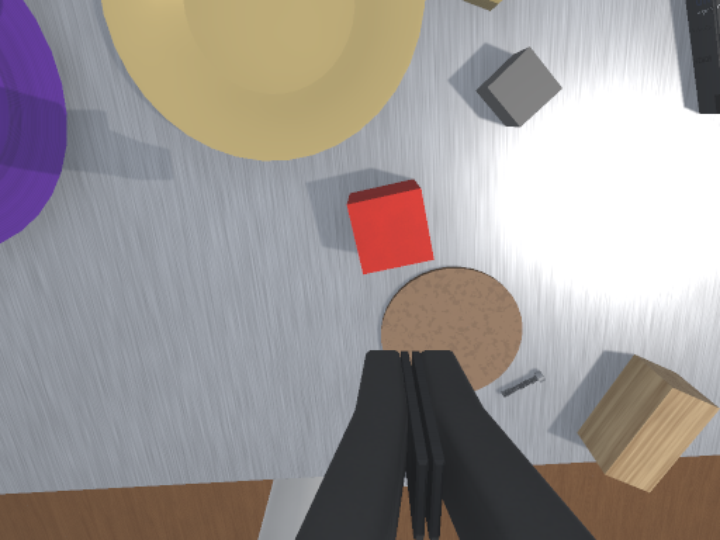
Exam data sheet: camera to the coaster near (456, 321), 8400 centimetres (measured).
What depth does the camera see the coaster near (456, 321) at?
8400 centimetres can't be right. It looks like about 30.5 centimetres.
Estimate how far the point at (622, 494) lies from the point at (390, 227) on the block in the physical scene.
155.9 centimetres
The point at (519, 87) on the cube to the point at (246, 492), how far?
148.2 centimetres
